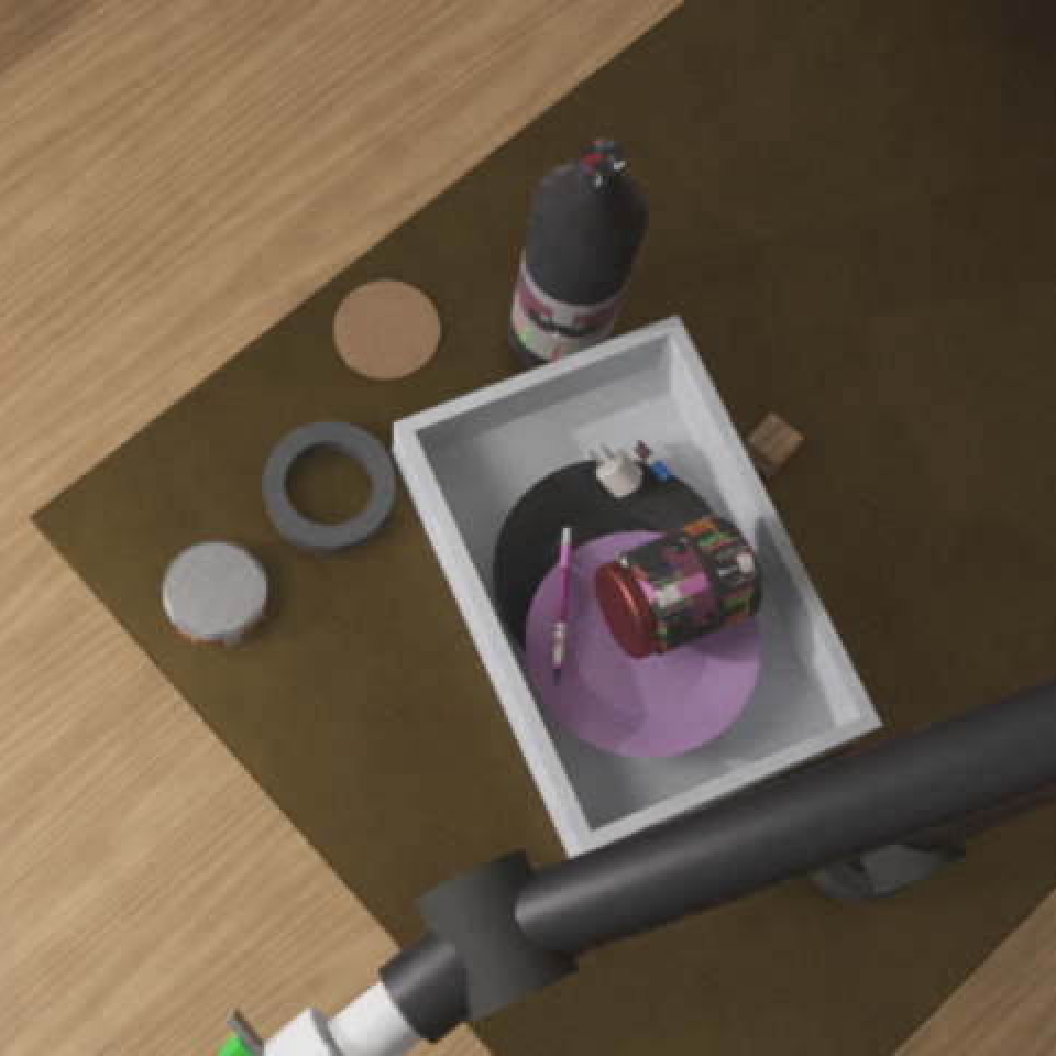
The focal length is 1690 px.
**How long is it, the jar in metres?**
Around 0.13 meters.

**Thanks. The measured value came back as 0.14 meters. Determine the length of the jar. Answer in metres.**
0.14 meters.

